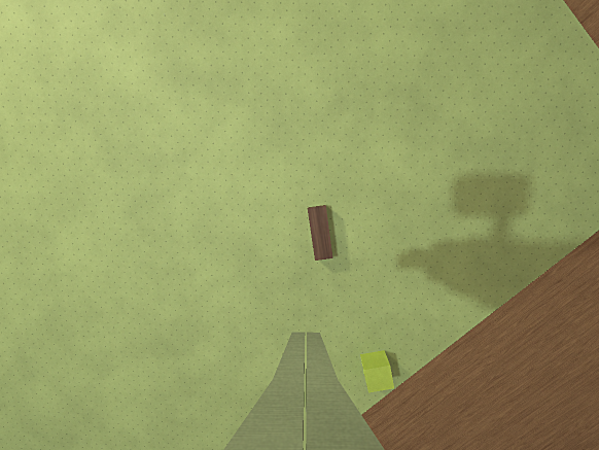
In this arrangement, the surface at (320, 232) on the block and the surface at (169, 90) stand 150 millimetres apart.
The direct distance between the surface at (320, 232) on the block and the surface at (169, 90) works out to 150 millimetres.
